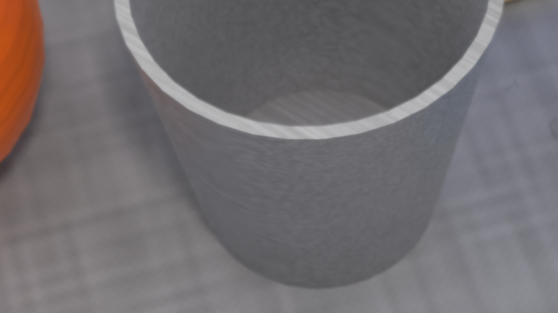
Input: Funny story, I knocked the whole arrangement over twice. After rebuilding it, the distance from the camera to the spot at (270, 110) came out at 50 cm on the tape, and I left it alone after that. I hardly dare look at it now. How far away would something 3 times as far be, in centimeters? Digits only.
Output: 150
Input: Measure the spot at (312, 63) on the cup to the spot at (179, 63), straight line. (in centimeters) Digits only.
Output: 4.8
